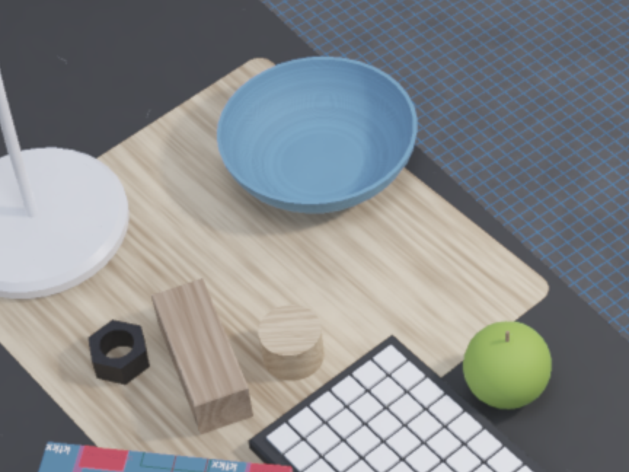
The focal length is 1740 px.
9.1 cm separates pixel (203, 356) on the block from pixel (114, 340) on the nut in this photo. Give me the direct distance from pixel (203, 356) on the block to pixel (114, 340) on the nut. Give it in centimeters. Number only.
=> 9.1
